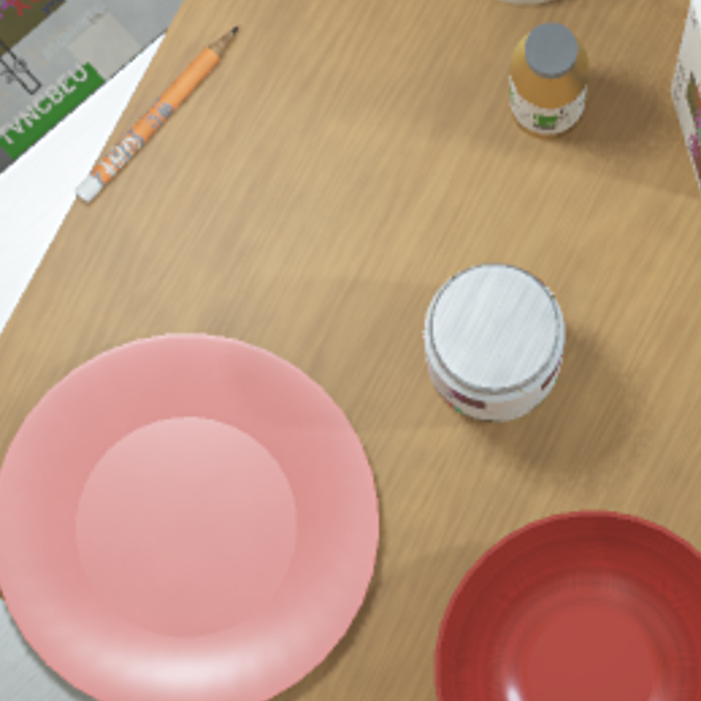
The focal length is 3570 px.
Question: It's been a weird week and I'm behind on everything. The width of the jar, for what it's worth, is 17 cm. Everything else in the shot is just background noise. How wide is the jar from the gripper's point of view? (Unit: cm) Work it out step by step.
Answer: True size ≈ 17.0 cm (given)
There's nothing to calculate: the width is 17.0 cm.
